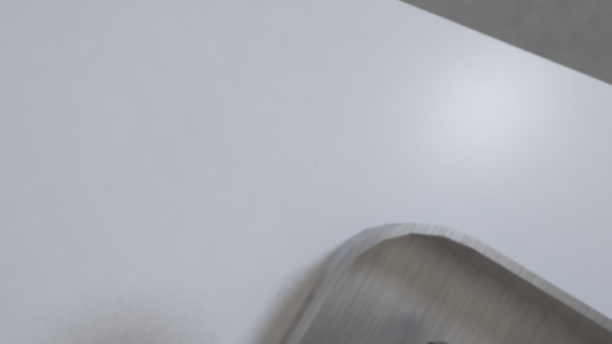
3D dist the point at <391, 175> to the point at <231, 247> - 8 centimeters
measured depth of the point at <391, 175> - 16.2 centimeters
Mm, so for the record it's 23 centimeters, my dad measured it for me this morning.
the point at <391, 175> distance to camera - 23 centimeters
